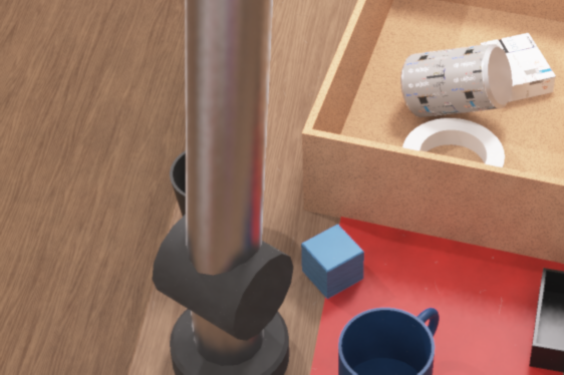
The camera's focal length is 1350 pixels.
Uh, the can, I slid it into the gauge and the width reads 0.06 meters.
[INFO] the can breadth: 0.06 meters
